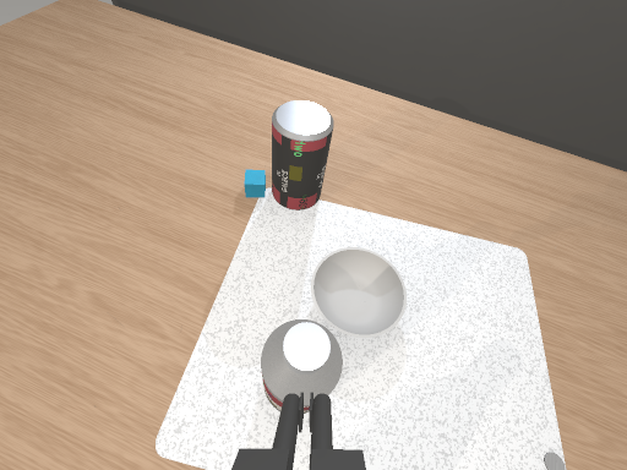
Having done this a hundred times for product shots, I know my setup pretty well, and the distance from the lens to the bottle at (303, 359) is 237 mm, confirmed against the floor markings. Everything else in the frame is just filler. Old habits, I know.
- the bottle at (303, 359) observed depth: 237 mm
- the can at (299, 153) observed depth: 404 mm
